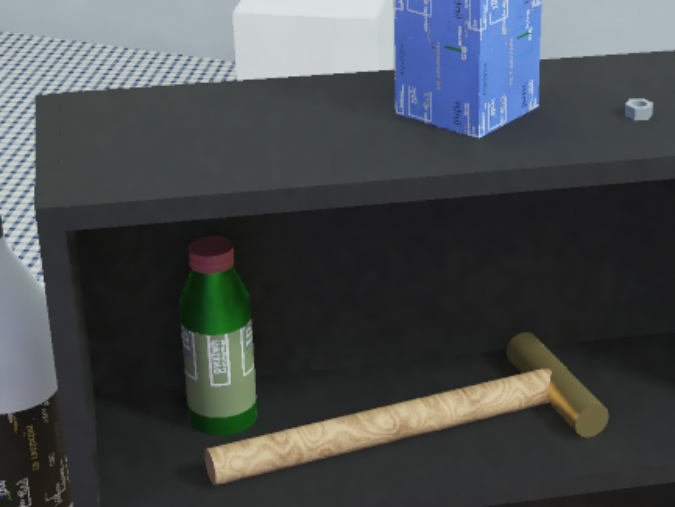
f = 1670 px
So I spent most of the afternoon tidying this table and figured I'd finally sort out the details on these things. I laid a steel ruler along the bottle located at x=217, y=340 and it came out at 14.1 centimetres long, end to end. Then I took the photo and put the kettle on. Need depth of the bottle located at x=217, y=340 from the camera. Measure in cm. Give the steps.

Physical size = 14.1 cm, as given
Edges: (210, 237), (223, 434)
Apparent size = sqrt((223 - 210)^2 + (434 - 237)^2) = 197 px
Depth = focal length * physical size / apparent size = 1670 * 14.1 / 197 = 119.5 cm
